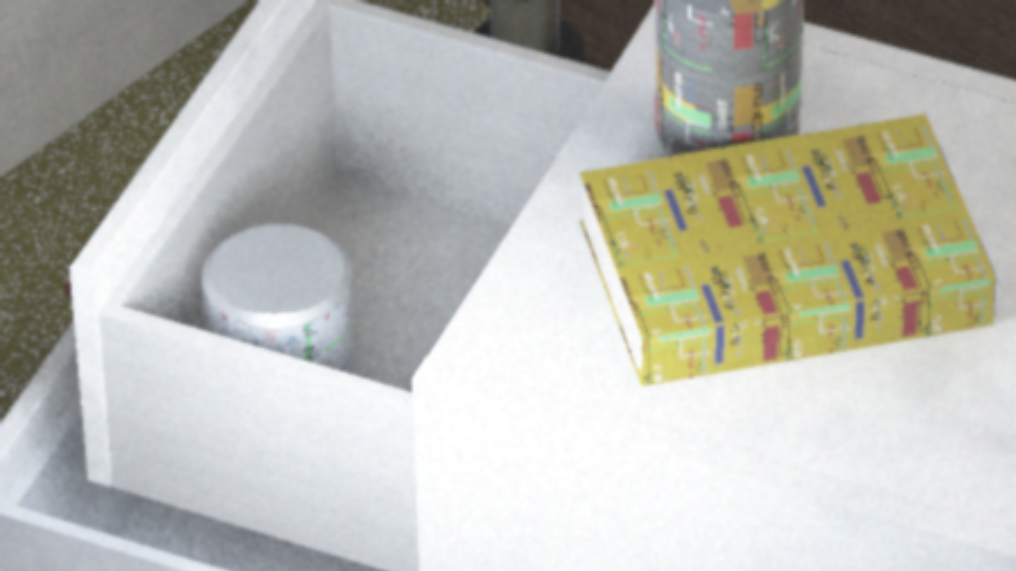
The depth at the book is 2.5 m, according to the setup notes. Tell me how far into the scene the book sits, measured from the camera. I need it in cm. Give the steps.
Distance from the camera = 250.0 cm (from the question)
So the depth is 250.0 cm.
